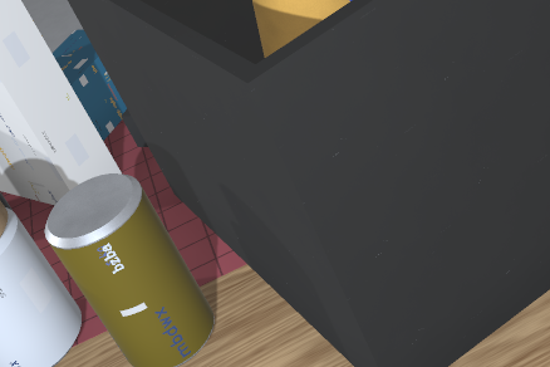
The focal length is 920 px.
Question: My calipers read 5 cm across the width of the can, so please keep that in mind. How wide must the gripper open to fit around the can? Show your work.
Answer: Physical size ~ 5.0 cm (from the question)
There's nothing to calculate: the width is 5.0 cm.
